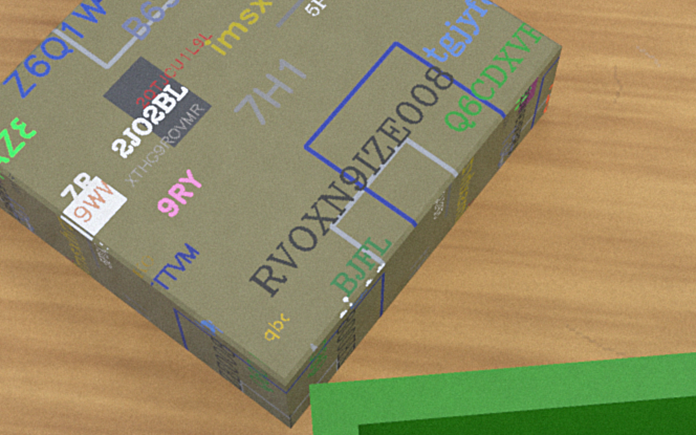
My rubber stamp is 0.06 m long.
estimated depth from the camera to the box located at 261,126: 0.28 m
